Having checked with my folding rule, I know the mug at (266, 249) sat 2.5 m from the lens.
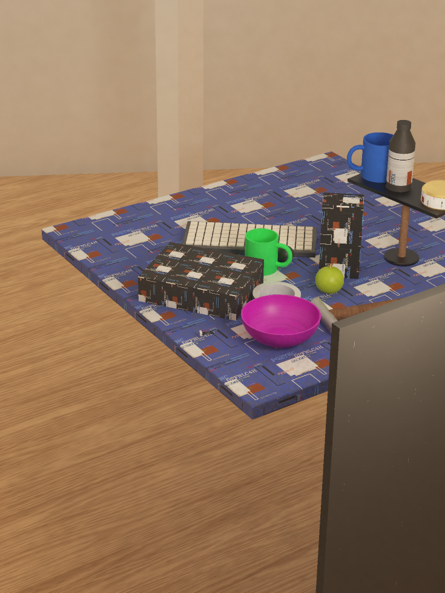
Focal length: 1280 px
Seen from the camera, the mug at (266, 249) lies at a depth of 2.5 m.
